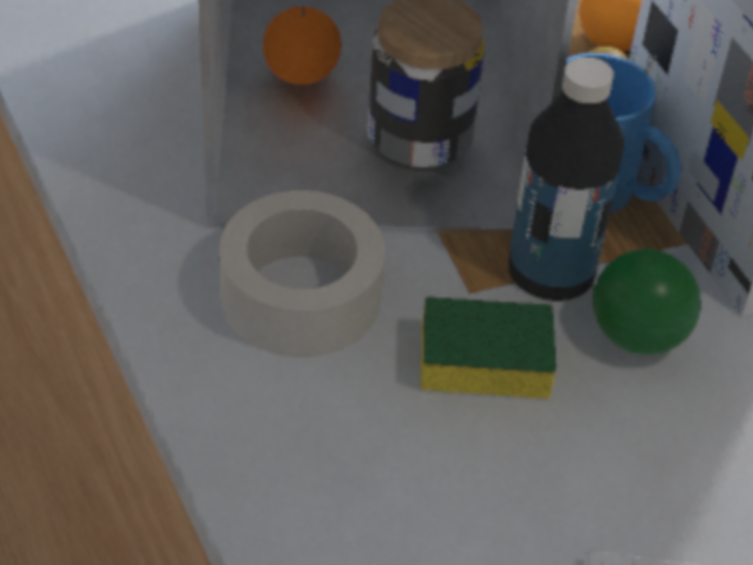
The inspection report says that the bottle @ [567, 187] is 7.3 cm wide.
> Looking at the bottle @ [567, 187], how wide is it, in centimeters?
7.3 cm
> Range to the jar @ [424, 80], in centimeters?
Roughly 130.6 cm
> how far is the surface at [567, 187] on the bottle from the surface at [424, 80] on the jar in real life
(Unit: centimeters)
Roughly 18.1 cm
